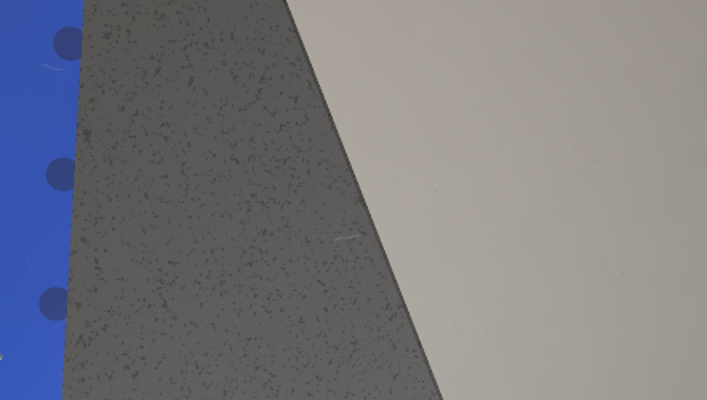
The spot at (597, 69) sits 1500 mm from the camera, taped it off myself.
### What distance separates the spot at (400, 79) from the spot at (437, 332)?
Straight line: 483 mm.

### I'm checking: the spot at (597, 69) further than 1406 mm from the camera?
Yep

